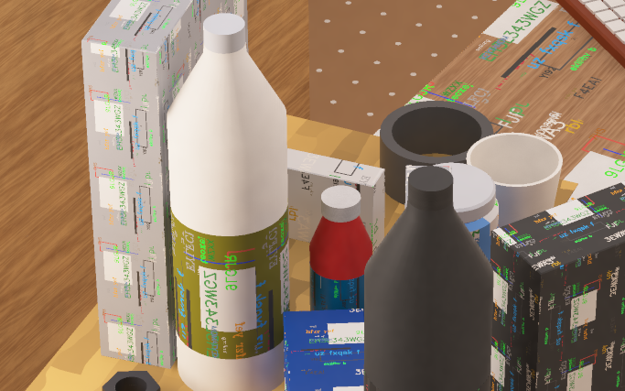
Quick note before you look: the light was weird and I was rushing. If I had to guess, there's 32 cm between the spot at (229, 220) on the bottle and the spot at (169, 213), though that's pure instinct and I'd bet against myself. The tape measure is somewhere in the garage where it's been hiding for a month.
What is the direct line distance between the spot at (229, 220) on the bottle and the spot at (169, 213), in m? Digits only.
0.07
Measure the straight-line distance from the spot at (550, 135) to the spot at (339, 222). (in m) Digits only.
0.4
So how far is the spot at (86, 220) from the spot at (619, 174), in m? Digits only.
0.6
